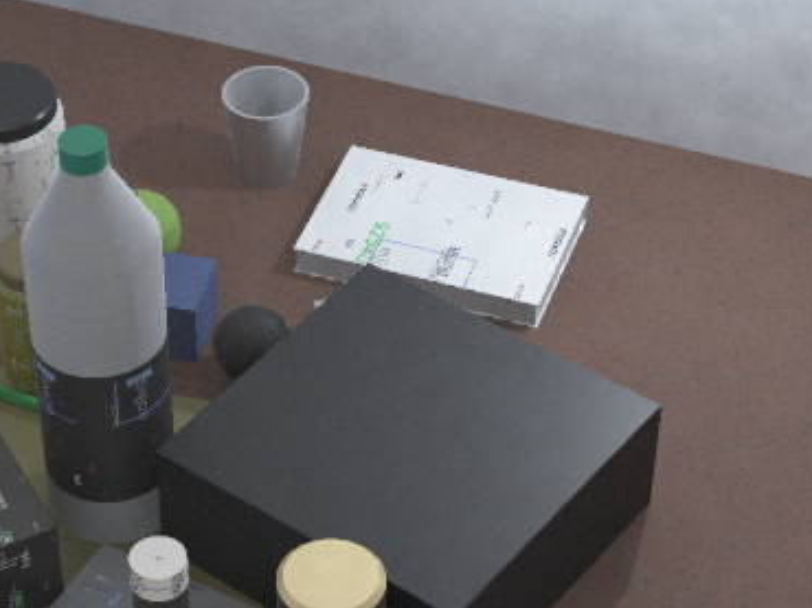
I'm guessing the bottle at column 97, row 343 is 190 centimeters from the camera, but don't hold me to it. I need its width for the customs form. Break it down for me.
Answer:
Depth ≈ 165.1 cm
Edges: (31, 338), (164, 330)
Apparent size = √((164 - 31)² + (338 - 330)²) = 133 px
Focal length ≈ 2620 px
Actual size = depth × apparent size / focal length = 165.1 × 133 / 2620 = 8.4 cm
